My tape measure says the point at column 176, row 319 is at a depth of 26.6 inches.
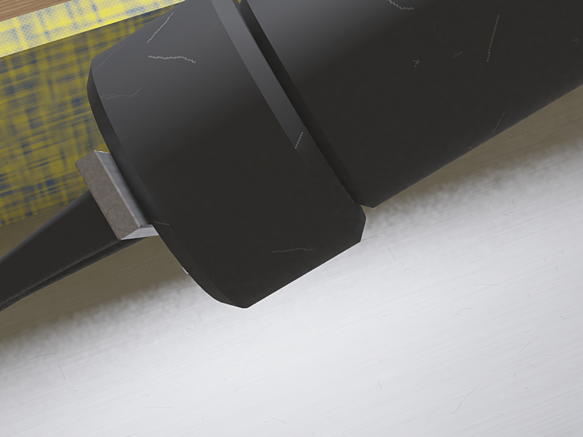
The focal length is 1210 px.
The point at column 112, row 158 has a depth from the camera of 11 inches.
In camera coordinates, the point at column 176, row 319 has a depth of 26.6 inches.
